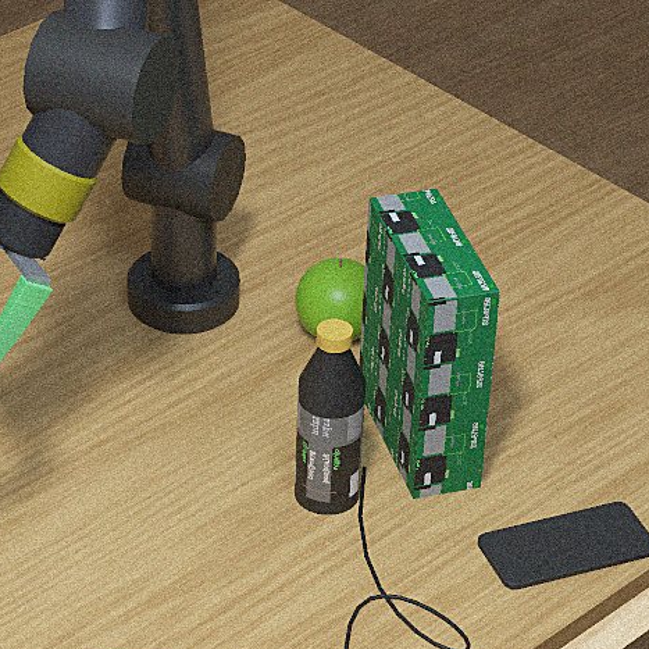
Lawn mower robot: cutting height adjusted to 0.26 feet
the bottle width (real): 0.2 feet.
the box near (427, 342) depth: 6.6 feet.
